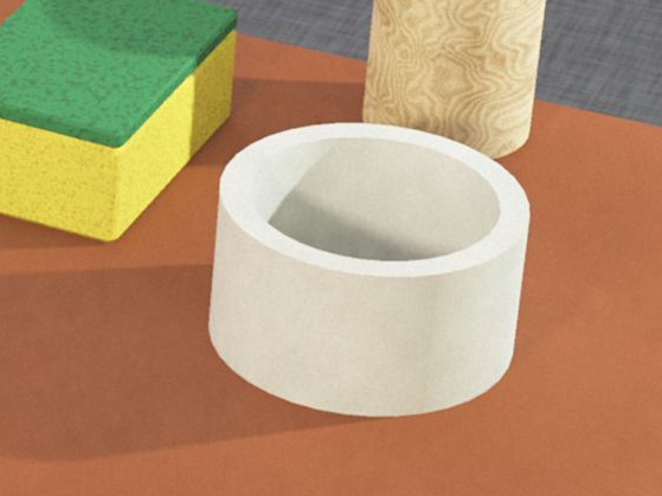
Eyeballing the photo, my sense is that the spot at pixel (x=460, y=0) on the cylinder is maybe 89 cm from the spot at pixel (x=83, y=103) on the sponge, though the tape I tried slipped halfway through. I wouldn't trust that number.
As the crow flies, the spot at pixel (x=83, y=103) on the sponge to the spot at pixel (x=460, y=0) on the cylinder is 13 cm.
